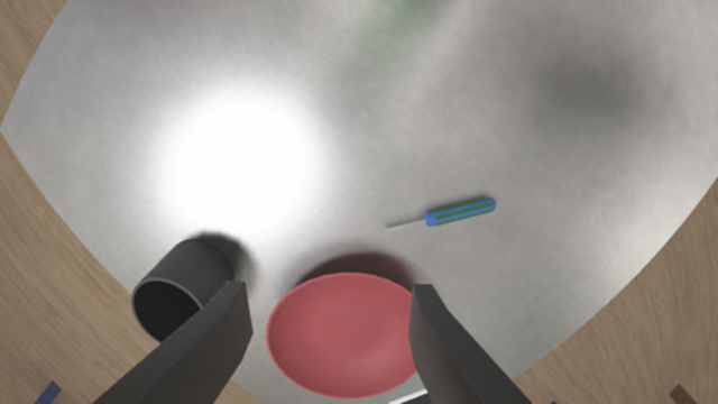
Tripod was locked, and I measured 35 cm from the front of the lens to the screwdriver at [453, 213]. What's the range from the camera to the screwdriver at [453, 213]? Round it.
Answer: 35 cm
